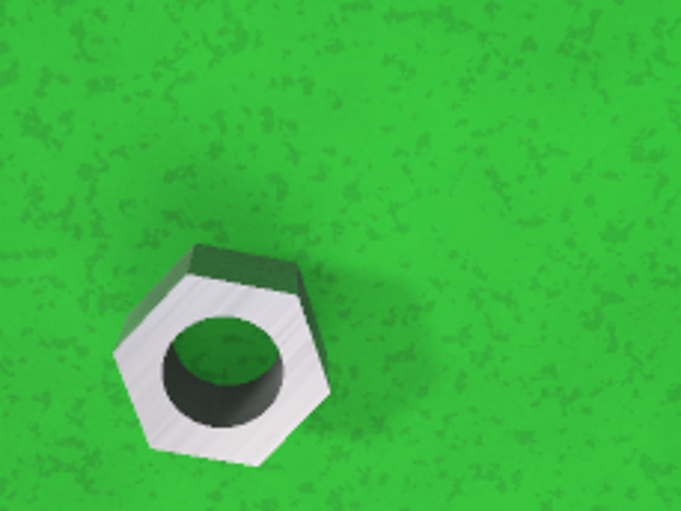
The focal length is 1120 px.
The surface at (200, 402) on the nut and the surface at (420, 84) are 0.07 m apart.
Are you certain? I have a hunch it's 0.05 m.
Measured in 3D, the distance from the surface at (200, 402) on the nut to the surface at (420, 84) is 0.07 m.
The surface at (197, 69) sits 0.19 m from the camera.
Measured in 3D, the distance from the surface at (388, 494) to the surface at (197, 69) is 0.09 m.
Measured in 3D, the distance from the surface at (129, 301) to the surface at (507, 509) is 0.08 m.
